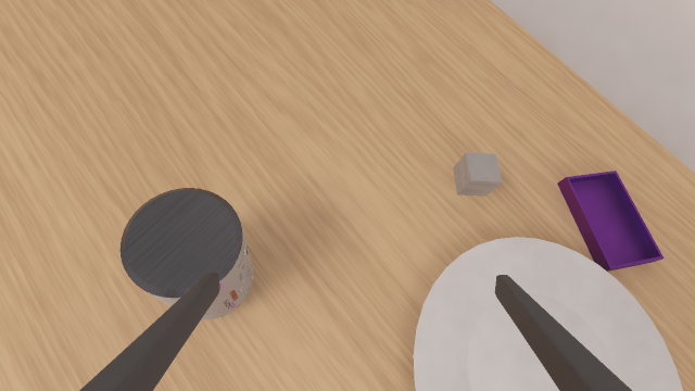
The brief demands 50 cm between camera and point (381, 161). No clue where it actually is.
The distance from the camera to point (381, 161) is 42 cm.
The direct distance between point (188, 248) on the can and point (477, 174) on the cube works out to 28 cm.
